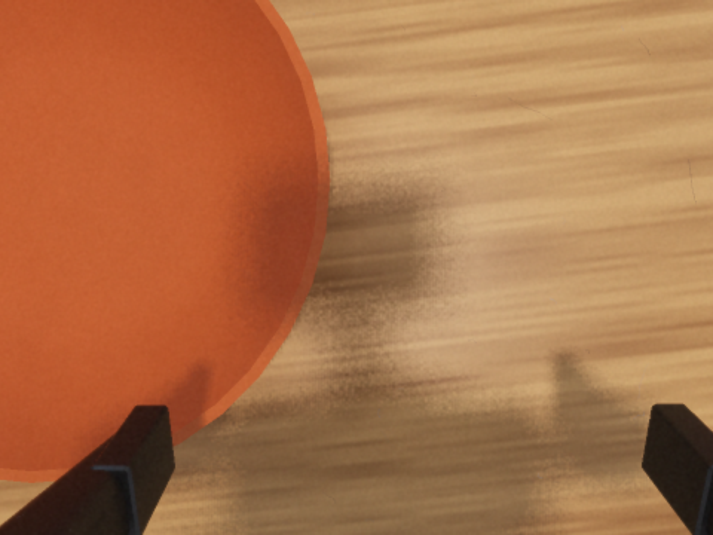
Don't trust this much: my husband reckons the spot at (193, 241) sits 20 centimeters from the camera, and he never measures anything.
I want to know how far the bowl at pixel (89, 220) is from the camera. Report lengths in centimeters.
17.9 cm.

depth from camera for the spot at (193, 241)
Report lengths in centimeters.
17.7 cm.

